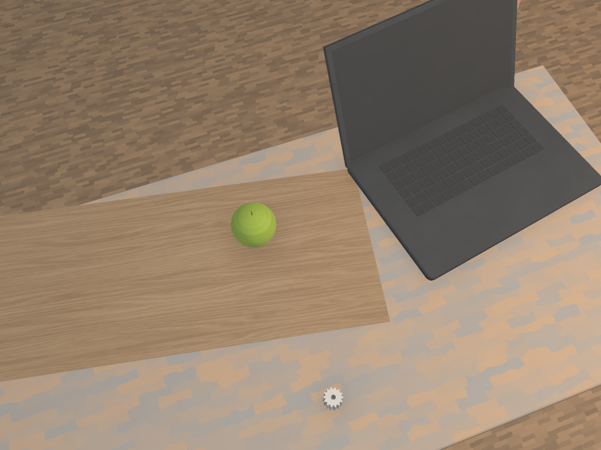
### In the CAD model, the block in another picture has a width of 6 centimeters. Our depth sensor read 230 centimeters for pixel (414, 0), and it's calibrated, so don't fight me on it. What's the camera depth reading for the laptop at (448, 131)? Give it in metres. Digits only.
1.054

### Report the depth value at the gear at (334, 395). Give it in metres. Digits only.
0.836

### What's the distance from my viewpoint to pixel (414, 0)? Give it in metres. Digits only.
2.3

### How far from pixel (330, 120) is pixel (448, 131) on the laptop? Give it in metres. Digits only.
1.008

